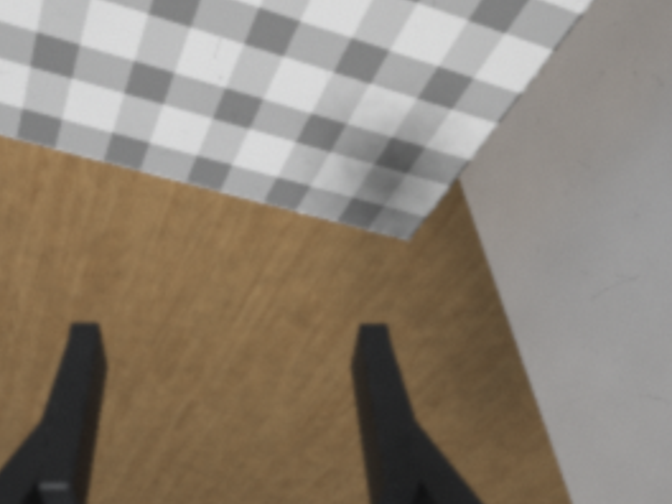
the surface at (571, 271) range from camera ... 344 mm
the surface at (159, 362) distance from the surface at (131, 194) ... 683 mm
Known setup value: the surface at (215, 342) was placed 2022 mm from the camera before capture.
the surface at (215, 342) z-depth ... 2022 mm
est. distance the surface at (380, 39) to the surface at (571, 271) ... 144 mm
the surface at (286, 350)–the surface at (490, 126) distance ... 1813 mm
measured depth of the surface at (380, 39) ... 275 mm
